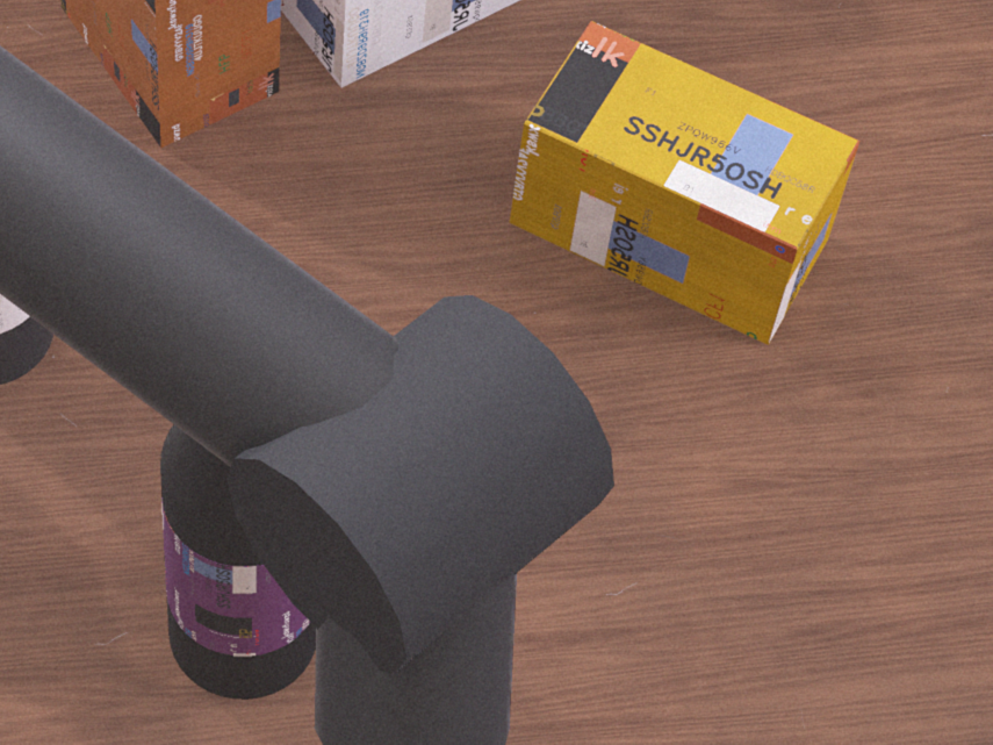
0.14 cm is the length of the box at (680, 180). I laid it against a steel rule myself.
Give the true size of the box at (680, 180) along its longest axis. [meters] Roughly 0.136m. The 0.14 cm figure must have the wrong number or unit.
